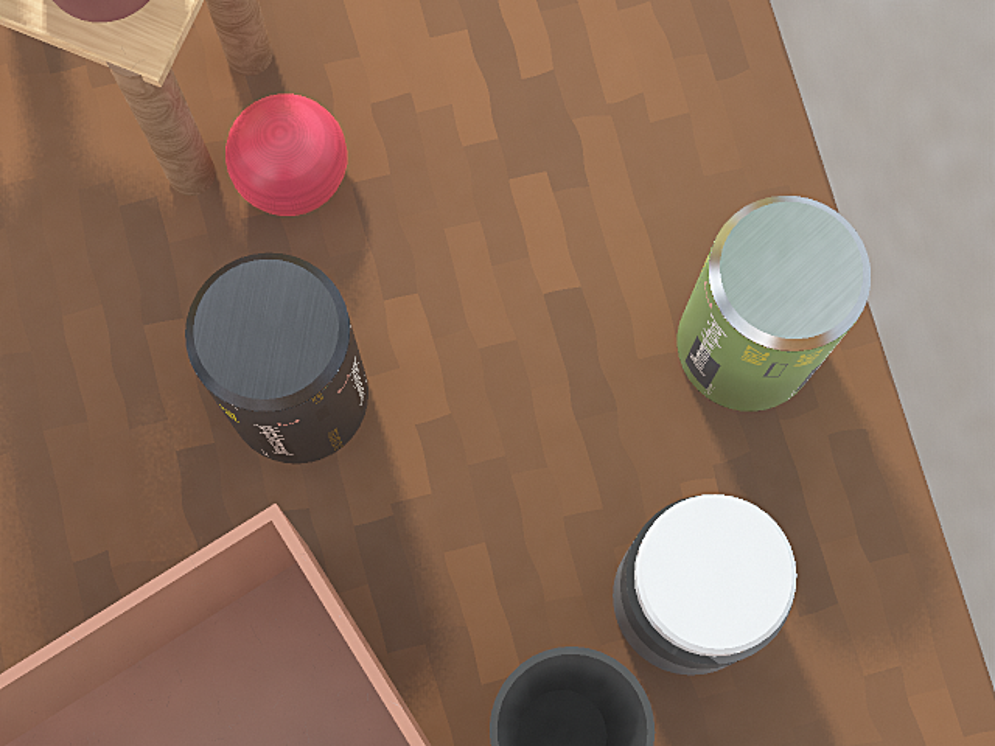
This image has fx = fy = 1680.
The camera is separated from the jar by 67 centimeters.
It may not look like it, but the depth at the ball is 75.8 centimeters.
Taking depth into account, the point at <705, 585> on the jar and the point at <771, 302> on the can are 11.6 centimeters apart.
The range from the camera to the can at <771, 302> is 67.4 centimeters.
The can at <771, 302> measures 6.3 centimeters across.
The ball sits 75.8 centimeters from the camera.
